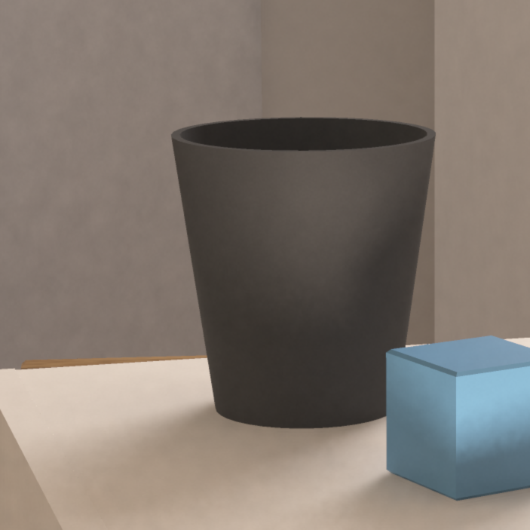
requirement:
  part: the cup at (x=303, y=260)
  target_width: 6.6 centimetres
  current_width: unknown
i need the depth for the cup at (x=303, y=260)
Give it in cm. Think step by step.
Real size ≈ 7.6 cm
Endpoints: (193, 272), (415, 272)
Size in the image = 415 - 193 = 222 px
Focal length ≈ 2510 px
Depth = focal length · real size / size in the image = 2510 · 7.6 / 222 = 85.9 cm
